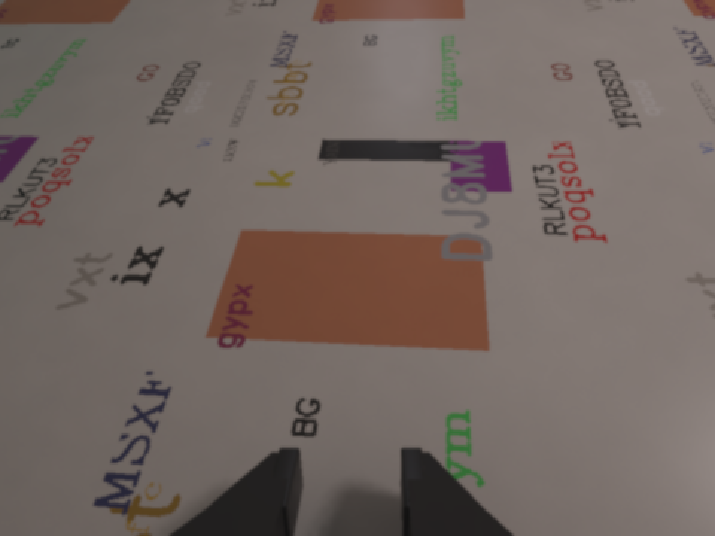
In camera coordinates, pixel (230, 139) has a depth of 0.274 m.
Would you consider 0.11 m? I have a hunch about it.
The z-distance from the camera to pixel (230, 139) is 0.274 m.
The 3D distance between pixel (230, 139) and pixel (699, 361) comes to 0.244 m.
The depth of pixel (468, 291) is 0.198 m.
